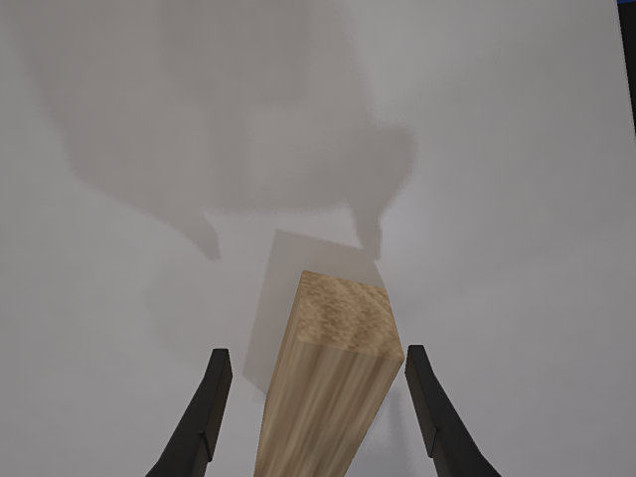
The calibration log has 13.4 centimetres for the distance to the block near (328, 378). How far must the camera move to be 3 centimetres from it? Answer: 10.4 centimetres.
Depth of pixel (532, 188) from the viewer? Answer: About 14.6 centimetres.
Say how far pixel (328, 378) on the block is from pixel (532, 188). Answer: About 11 centimetres.
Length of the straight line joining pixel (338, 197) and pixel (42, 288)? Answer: About 14.6 centimetres.
